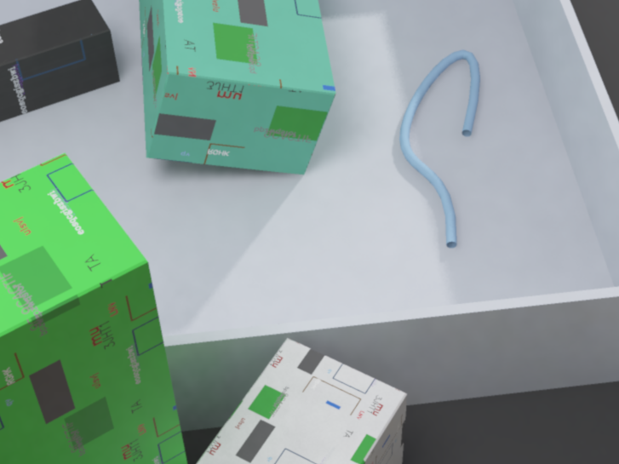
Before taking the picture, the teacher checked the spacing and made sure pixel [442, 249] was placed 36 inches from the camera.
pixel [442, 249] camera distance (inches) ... 36
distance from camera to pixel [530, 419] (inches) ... 32.3
